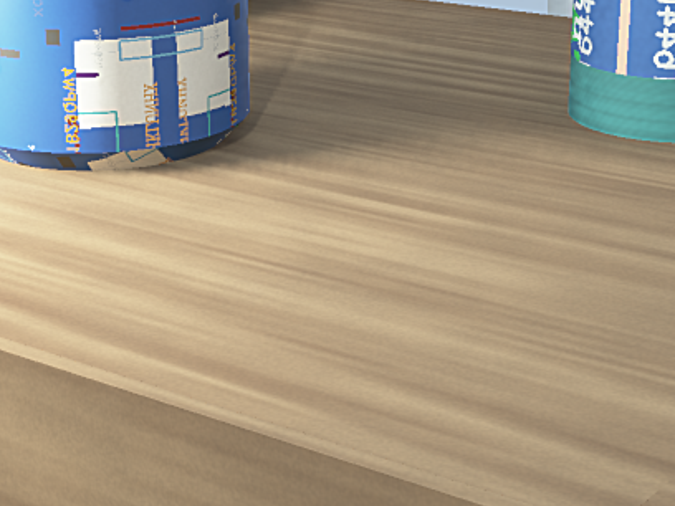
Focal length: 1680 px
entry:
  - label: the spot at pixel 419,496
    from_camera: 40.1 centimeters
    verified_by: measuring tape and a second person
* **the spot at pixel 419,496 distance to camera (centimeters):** 40.1
